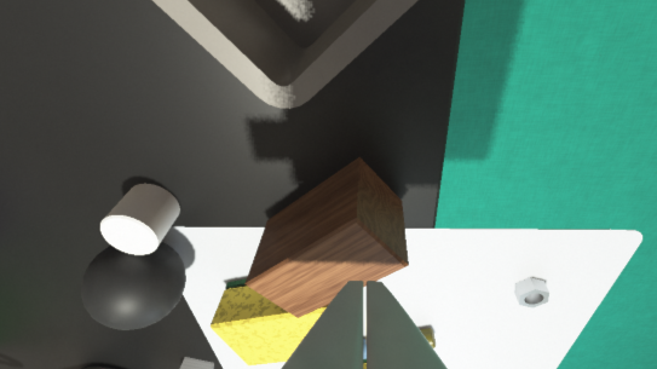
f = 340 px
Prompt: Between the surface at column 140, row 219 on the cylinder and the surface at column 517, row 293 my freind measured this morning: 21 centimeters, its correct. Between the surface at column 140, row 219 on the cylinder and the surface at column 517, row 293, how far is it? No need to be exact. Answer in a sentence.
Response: The Euclidean distance from the surface at column 140, row 219 on the cylinder to the surface at column 517, row 293 measures 21 centimeters.

